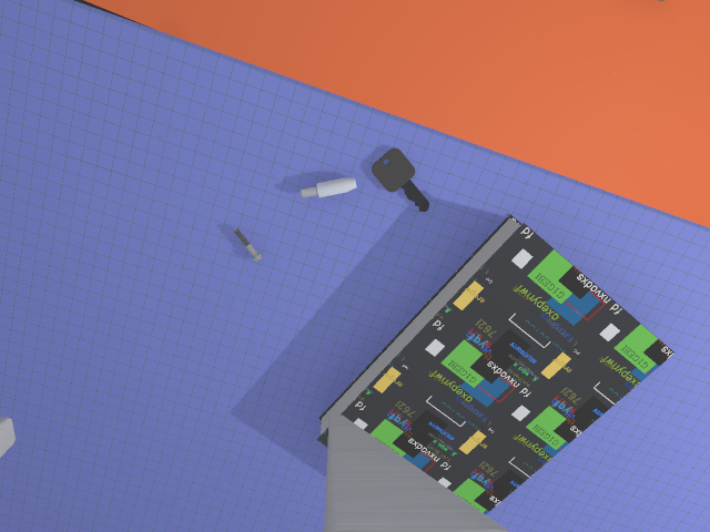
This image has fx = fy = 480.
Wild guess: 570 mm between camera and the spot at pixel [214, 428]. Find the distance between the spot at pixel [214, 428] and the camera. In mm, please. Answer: 367 mm
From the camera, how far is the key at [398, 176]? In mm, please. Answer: 307 mm
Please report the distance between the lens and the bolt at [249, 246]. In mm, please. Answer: 317 mm
